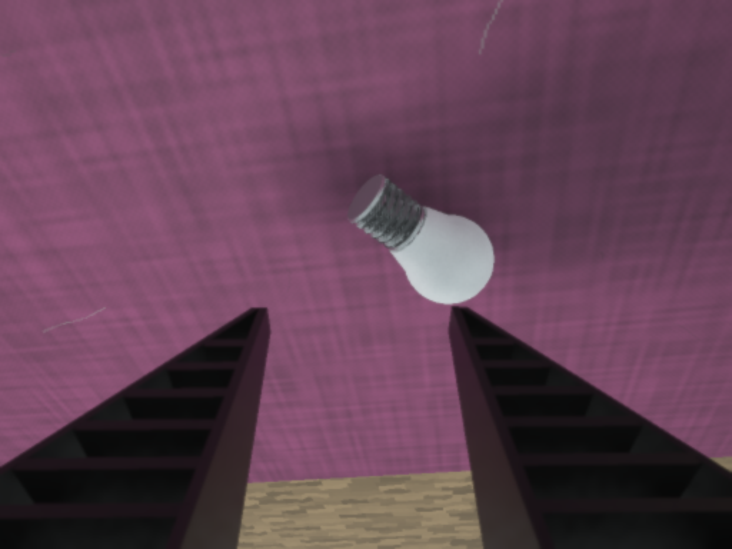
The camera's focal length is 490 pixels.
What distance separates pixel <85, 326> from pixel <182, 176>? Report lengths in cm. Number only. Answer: 9
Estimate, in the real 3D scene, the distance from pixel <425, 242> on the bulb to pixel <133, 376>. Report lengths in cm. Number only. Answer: 15.6
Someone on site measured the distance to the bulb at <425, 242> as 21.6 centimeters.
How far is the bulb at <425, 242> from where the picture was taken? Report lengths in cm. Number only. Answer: 21.6
